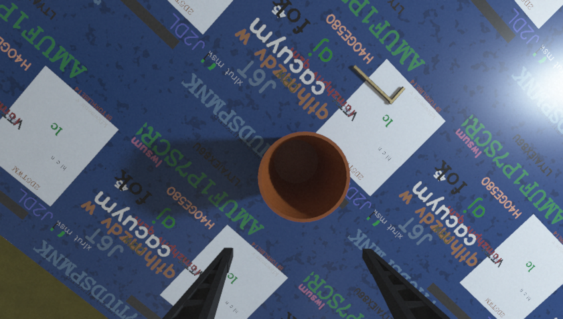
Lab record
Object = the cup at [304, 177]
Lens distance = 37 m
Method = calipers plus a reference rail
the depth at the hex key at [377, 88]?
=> approx. 35.6 cm
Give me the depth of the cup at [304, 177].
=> It looks closer to 36.9 cm, so I'd double-check that 37 m.
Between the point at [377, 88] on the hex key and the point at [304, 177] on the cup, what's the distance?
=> approx. 13 cm
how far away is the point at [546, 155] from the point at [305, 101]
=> approx. 29.7 cm
